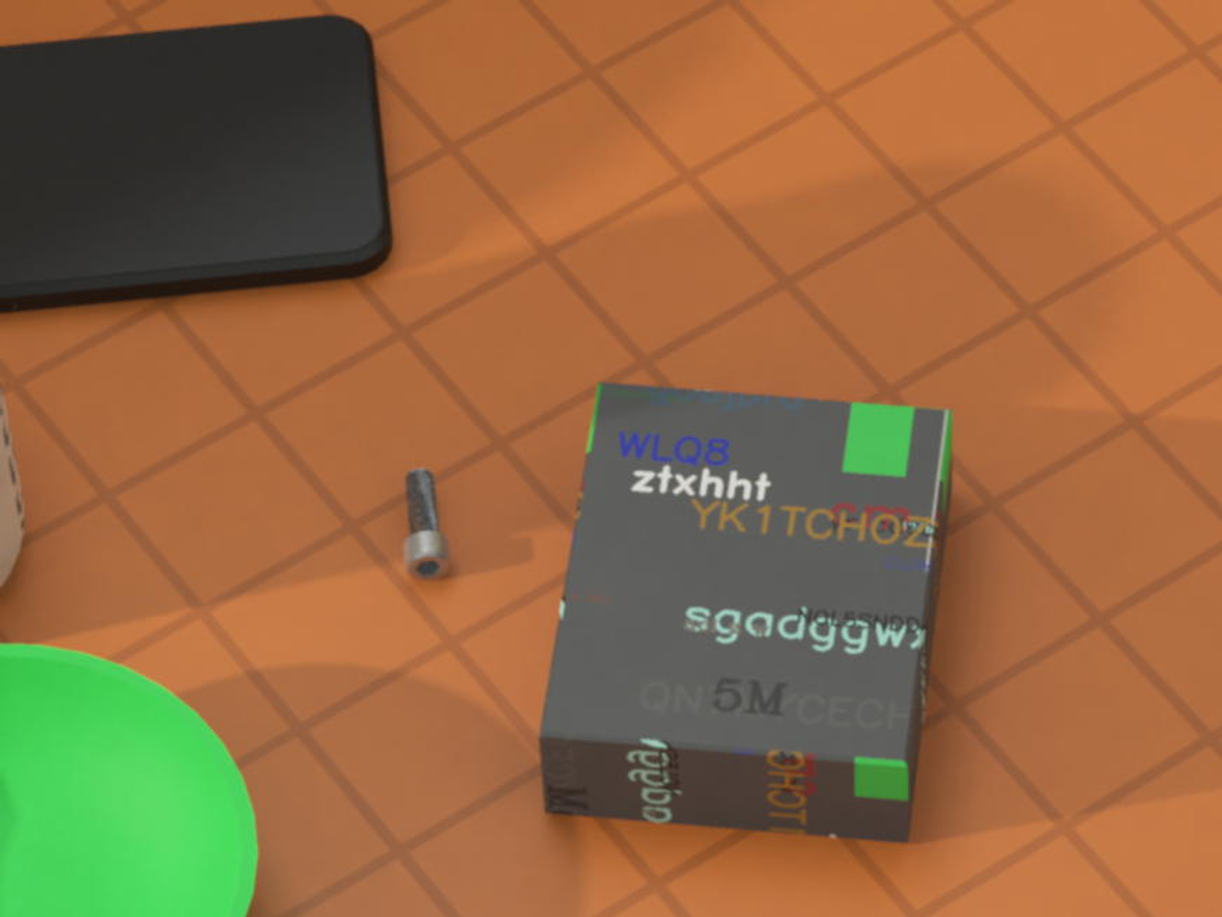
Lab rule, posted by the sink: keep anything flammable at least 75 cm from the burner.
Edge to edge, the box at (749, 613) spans 7 cm.
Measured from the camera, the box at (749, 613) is 124 cm away.
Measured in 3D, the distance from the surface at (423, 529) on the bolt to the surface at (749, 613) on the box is 8 cm.
